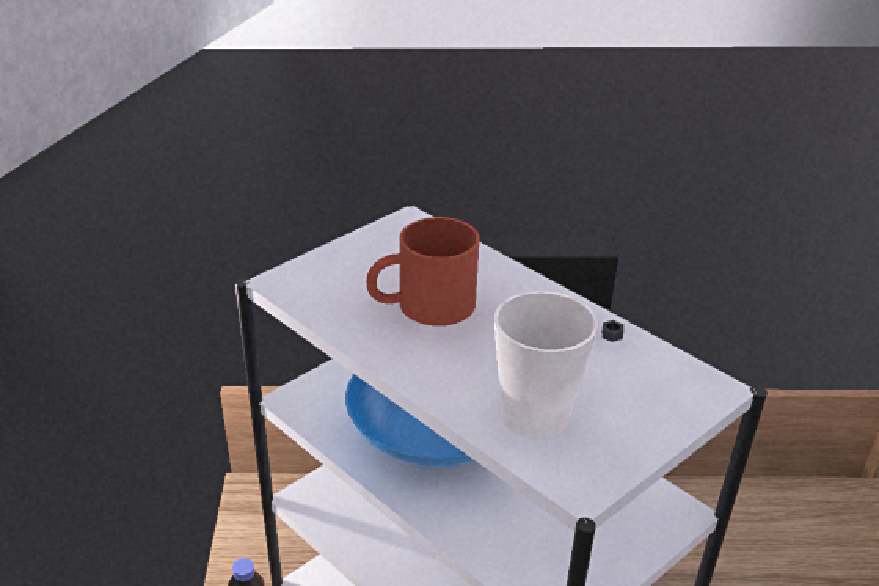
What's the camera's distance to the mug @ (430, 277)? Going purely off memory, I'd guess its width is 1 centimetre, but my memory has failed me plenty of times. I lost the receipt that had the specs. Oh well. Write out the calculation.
Actual size ≈ 9.9 cm
Edges: (371, 267), (476, 273)
Apparent size = √((476 - 371)² + (273 - 267)²) = 105 px
Focal length ≈ 1010 px
Depth = focal length × actual size / apparent size = 1010 × 9.9 / 105 = 95.2 cm
